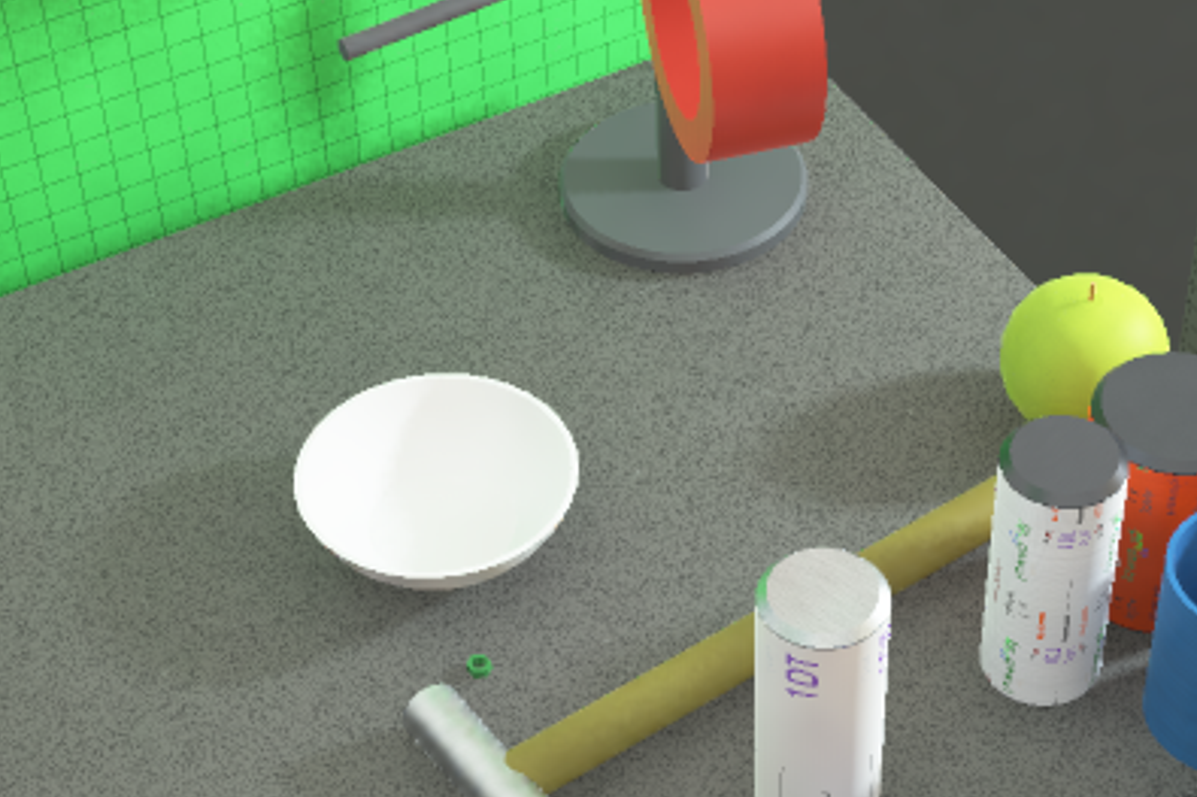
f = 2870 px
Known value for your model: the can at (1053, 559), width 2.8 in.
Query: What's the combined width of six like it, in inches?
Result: 16.8 in
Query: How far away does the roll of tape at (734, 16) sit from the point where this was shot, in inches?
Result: Approximately 61.8 in
